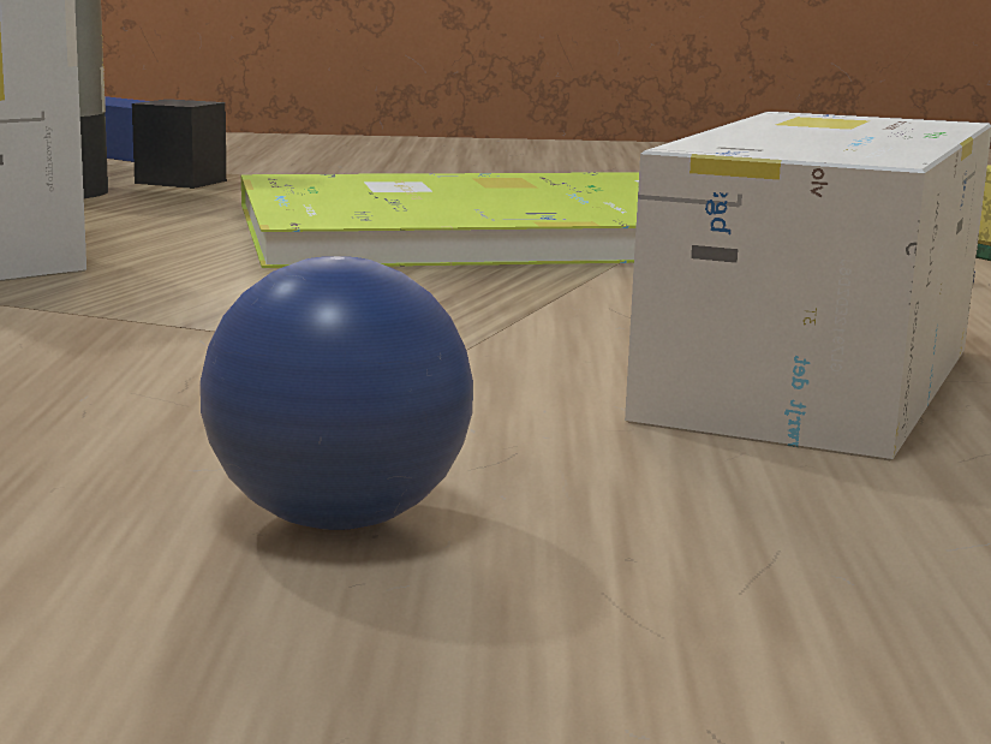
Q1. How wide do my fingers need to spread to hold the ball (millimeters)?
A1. The width of the ball is 54 millimeters.

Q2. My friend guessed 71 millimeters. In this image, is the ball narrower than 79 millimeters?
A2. yep

